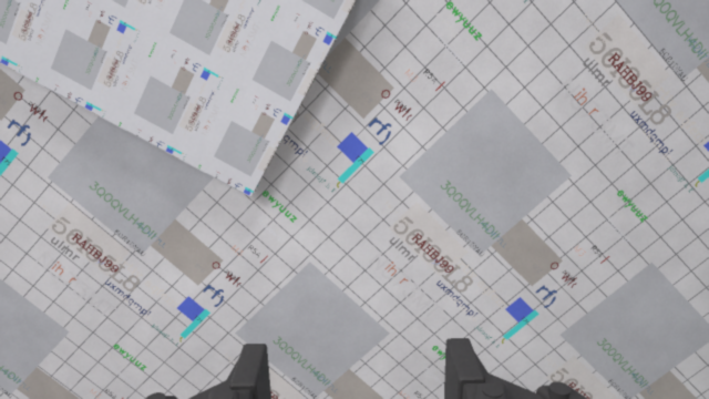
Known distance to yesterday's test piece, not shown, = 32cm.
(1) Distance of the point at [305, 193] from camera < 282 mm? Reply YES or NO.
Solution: NO.
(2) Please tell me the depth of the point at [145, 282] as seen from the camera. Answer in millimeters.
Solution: Around 394 mm.
